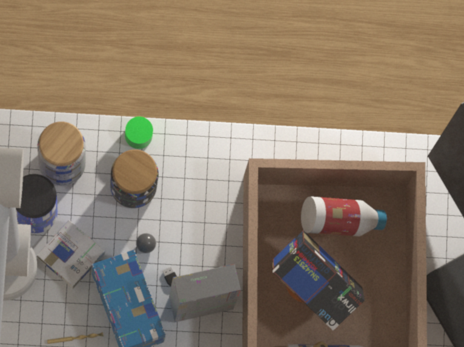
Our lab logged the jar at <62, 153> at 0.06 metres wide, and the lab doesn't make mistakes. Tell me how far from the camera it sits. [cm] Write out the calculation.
Real size = 6.0 cm (your figure)
Opposite edges: (38, 153), (85, 153)
Apparent size = 85 - 38 = 47 px
Focal length: about 2320 px
Distance from the camera = focal length * real size / apparent size = 2320 * 6.0 / 47 = 296.2 cm
